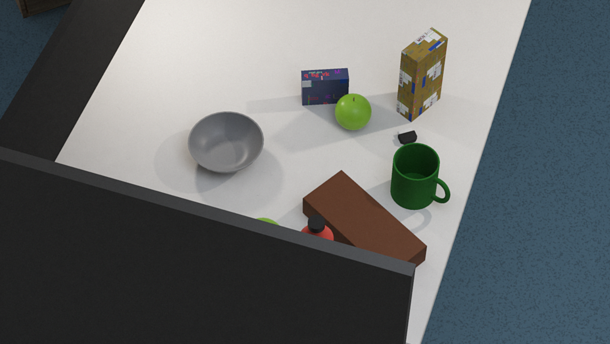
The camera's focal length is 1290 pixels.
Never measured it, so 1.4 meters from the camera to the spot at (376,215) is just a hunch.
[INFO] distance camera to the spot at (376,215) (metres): 2.4
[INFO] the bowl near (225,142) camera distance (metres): 2.5
